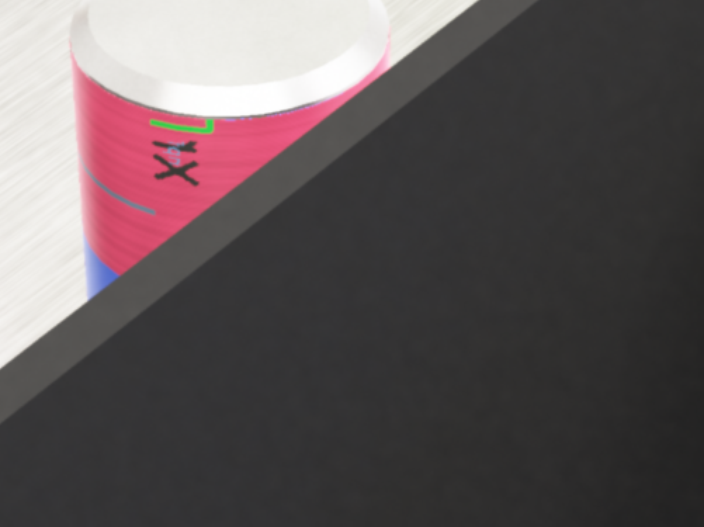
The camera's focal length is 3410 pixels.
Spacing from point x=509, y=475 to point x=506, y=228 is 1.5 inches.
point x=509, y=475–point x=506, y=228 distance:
1.5 inches
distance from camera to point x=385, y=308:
14.7 inches
